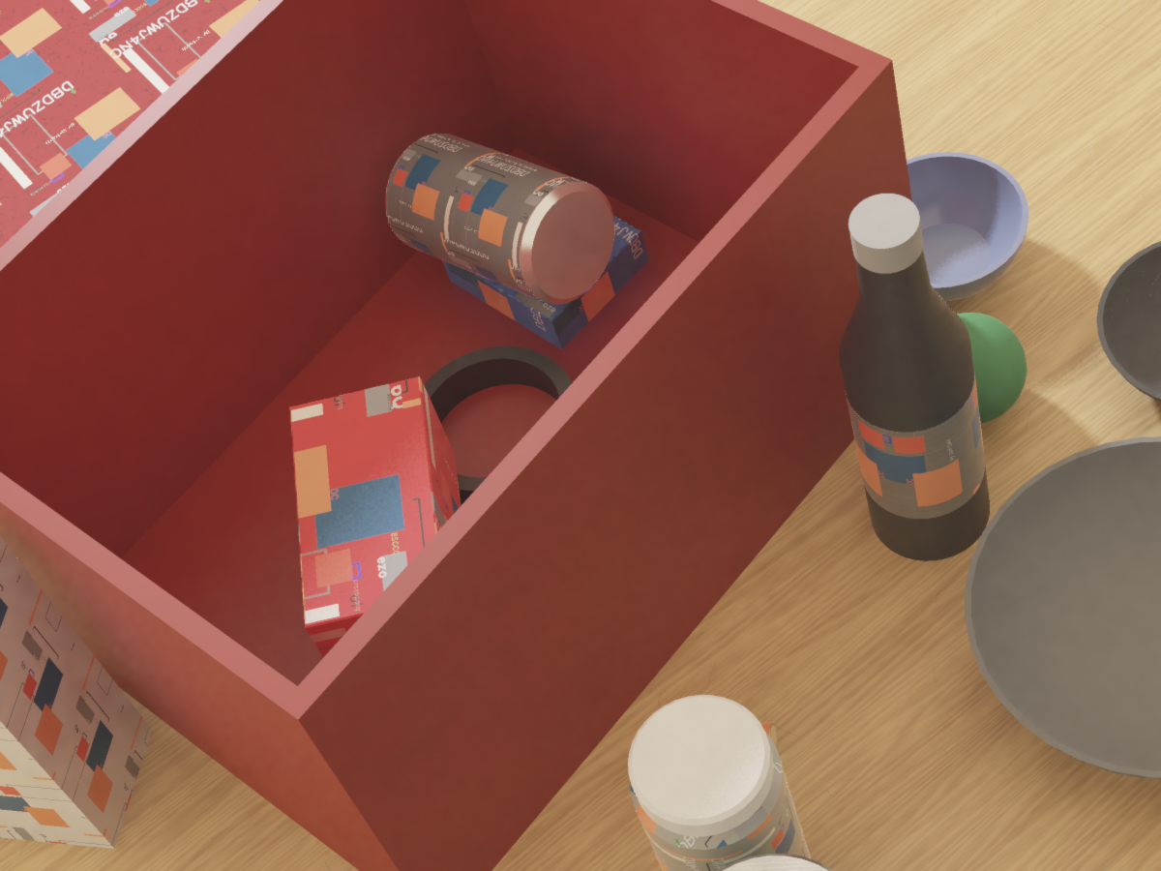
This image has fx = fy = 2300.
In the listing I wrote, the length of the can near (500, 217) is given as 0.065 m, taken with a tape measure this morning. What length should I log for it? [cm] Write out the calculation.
Physical size = 6.5 cm (as stated)
Answer: 6.5 cm
